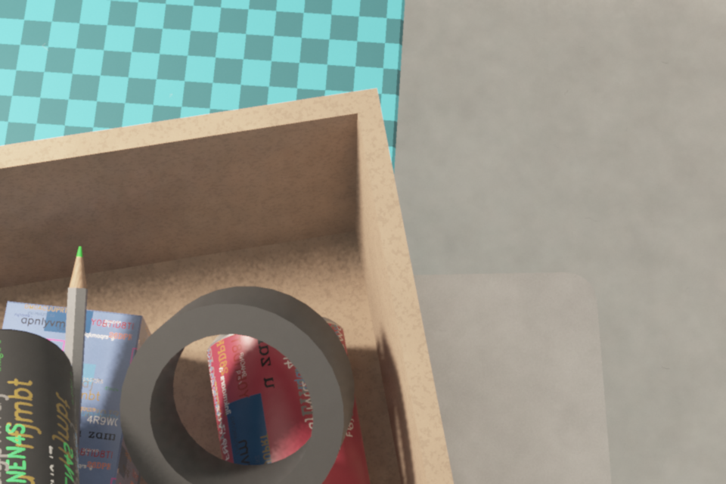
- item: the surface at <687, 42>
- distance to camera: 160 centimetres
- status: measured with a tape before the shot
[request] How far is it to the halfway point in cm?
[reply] 80
